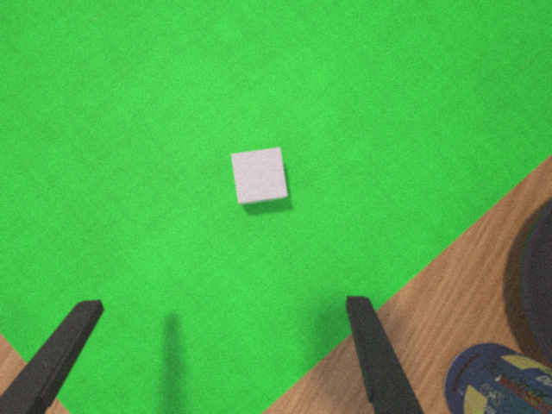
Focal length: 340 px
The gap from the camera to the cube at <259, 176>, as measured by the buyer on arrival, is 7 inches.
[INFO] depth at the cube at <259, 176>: 7 inches
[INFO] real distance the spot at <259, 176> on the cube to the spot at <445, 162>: 5 inches
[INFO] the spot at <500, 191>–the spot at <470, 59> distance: 3 inches
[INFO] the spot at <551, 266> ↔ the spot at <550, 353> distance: 2 inches
